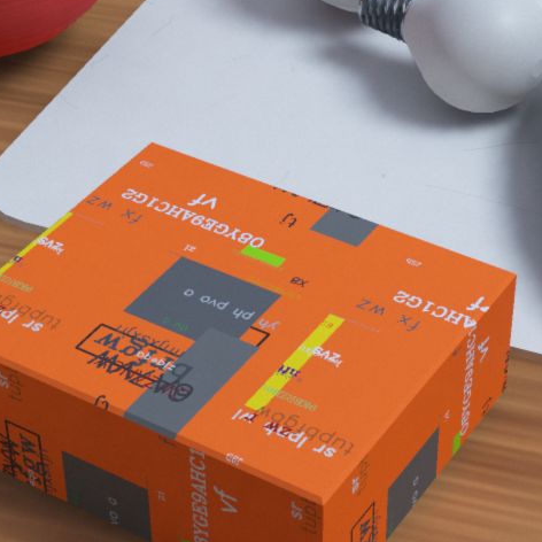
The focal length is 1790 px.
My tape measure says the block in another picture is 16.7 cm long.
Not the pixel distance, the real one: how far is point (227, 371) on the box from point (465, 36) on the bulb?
12.7 cm

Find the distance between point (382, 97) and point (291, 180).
4 cm

